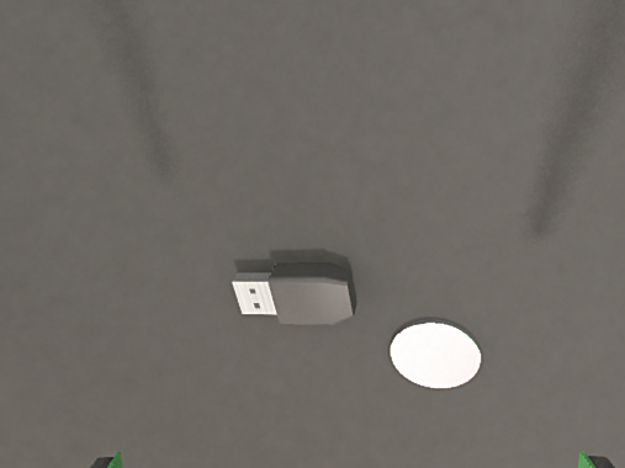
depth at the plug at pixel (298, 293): 15 cm
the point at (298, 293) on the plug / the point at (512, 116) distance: 7 cm
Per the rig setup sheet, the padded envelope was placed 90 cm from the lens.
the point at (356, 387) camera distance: 18 cm
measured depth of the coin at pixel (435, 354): 16 cm
